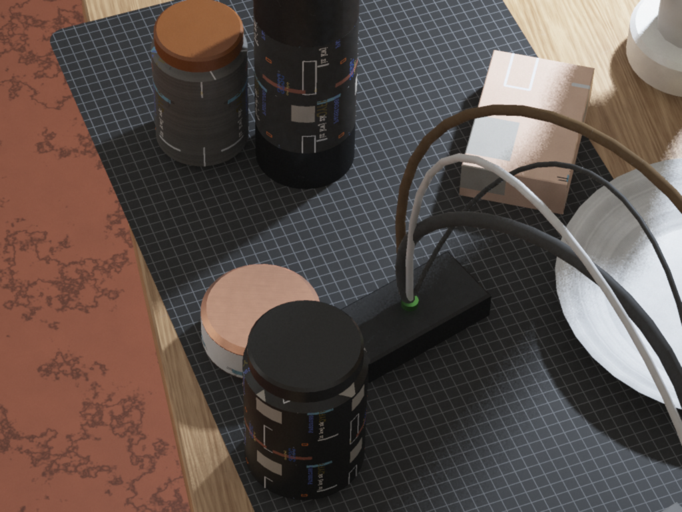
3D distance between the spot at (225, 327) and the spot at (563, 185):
0.28 metres
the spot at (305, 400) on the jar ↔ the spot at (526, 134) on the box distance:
0.36 metres
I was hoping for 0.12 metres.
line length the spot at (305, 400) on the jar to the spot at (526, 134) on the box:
0.36 metres
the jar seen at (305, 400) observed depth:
1.52 metres
